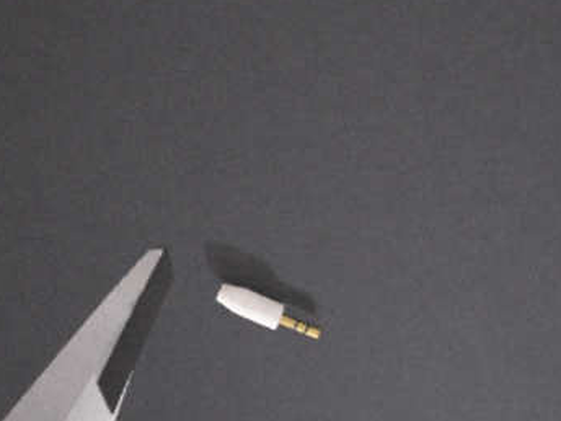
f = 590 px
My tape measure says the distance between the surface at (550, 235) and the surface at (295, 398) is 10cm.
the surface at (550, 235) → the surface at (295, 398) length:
10cm
